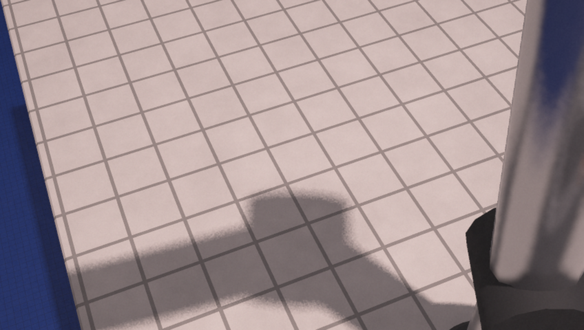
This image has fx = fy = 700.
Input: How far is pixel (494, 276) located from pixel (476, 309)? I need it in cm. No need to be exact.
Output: Close to 6 centimeters.
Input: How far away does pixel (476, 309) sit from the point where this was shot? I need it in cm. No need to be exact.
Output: Depth: 45 centimeters.
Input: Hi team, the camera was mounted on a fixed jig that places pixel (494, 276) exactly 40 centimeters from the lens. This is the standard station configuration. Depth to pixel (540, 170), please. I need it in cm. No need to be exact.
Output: The depth is 31 centimeters.
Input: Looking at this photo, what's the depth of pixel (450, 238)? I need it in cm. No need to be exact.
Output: That's 63 centimeters.
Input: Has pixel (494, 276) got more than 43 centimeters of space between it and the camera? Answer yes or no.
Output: no
